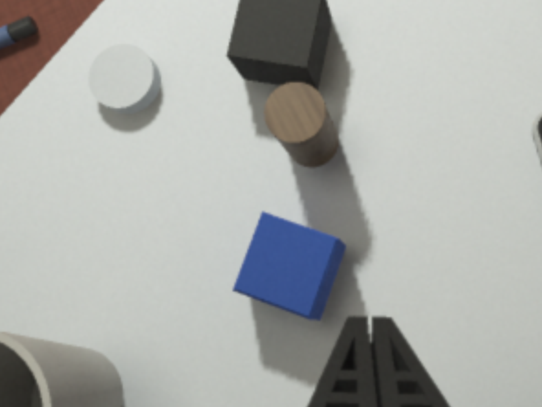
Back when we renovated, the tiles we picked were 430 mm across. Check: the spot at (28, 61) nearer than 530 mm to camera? Yes.
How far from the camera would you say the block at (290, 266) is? Around 361 mm.
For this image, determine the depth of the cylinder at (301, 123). Around 347 mm.
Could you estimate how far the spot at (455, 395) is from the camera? Around 377 mm.
